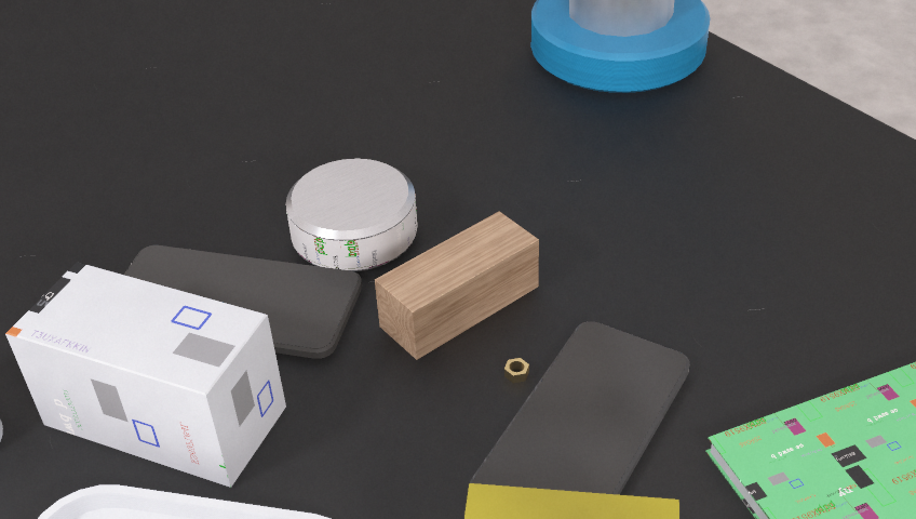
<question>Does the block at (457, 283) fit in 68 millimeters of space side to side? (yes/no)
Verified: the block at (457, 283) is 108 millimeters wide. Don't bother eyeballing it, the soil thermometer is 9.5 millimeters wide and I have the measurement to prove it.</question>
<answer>No</answer>
